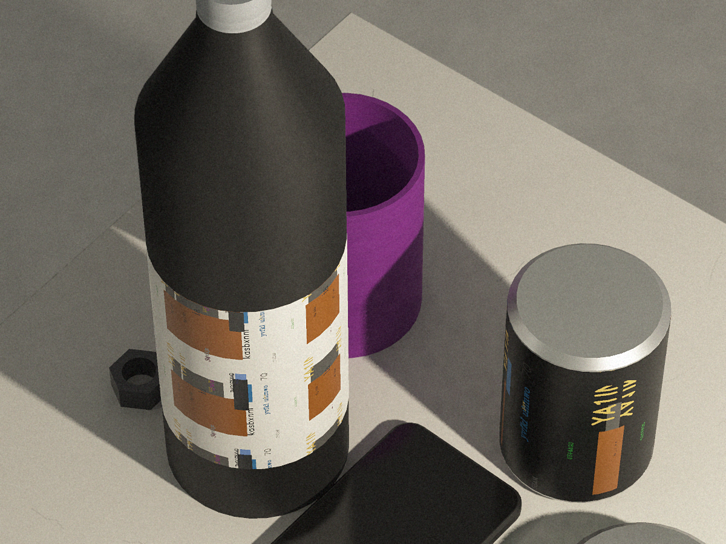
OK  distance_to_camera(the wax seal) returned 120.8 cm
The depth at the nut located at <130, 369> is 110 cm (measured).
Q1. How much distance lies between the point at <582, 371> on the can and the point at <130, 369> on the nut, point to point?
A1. 19.9 cm.

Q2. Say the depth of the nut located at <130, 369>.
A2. 110 cm.

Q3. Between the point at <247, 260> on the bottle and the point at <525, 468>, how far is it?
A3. 17.3 cm.

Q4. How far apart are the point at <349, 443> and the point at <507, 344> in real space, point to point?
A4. 9.1 cm.

